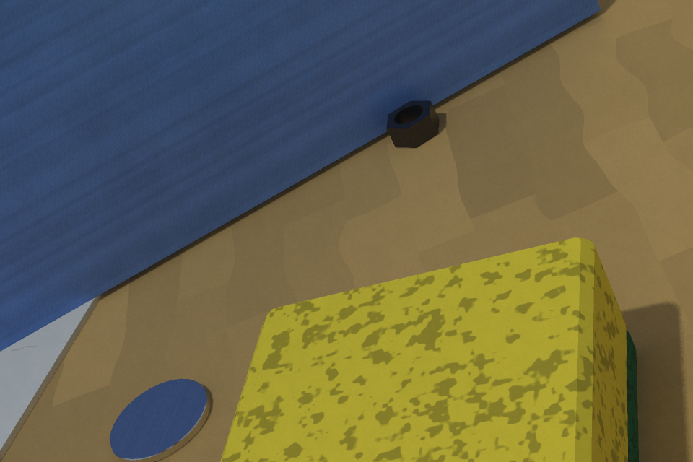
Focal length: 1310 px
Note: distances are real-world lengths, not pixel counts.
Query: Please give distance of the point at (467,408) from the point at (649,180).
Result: ~0.105 m
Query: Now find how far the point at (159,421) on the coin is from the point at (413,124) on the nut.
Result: ~0.109 m
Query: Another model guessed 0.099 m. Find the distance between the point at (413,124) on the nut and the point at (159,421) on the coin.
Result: ~0.109 m
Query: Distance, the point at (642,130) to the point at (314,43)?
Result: ~0.091 m
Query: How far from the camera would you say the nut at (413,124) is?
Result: ~0.356 m
